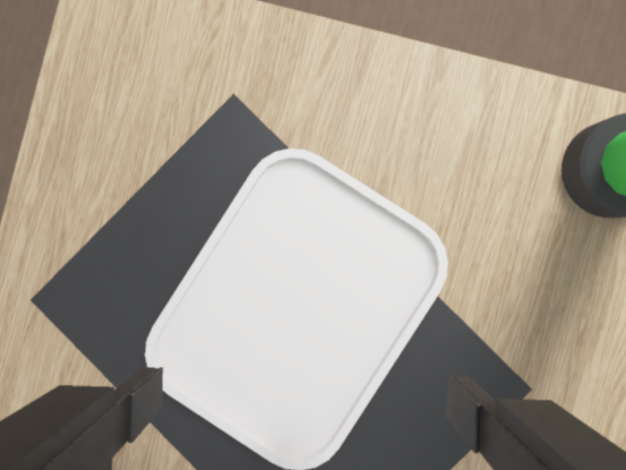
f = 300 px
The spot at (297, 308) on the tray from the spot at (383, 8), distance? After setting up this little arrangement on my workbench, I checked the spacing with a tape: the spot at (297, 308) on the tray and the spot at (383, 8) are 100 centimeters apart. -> 100 centimeters.
